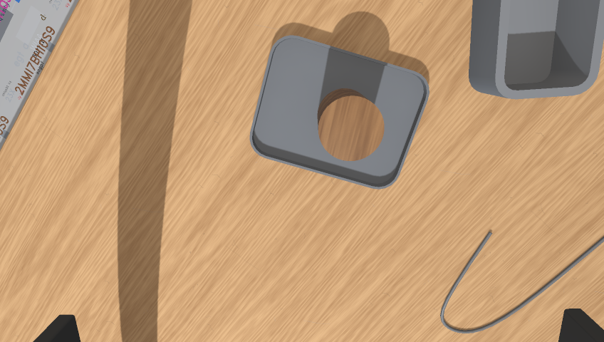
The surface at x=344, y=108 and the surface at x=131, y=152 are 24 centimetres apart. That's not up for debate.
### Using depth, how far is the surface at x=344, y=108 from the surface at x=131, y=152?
It's 24 centimetres, as stated.

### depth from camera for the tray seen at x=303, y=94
The camera is 38 centimetres from the tray seen at x=303, y=94.

